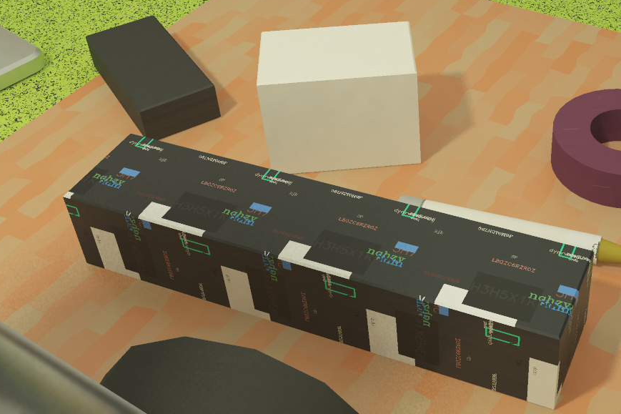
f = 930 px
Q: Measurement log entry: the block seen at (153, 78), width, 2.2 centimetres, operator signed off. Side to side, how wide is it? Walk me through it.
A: Real size = 2.2 cm (from the question)
So the width is 2.2 cm.
